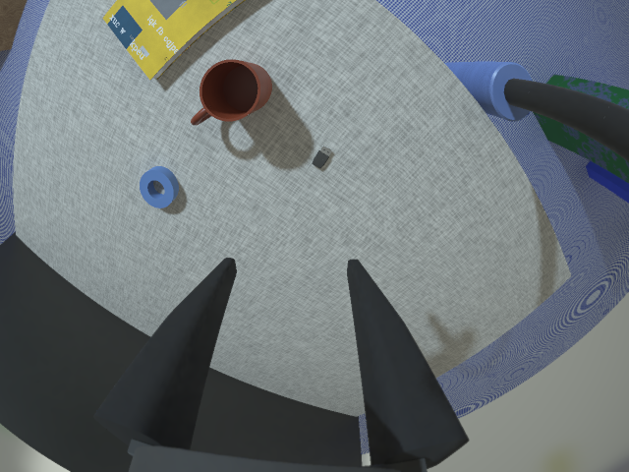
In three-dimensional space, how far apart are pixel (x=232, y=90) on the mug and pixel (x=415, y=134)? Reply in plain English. Roughly 25.3 cm in a straight line.
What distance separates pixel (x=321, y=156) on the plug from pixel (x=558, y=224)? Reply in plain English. Looks like 200.8 cm.
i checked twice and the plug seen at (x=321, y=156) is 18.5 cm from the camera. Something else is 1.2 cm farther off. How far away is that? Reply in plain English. It works out to 19.7 cm.
